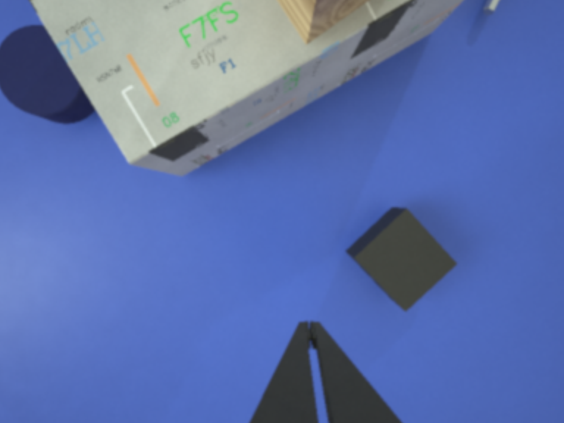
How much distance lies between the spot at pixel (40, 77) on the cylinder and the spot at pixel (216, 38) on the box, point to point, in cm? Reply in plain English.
approx 12.4 cm
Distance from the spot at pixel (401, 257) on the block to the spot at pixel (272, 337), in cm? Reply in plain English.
About 10.4 cm apart.
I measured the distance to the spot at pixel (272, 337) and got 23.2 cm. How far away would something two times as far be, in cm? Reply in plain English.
That would be 46.4 cm.
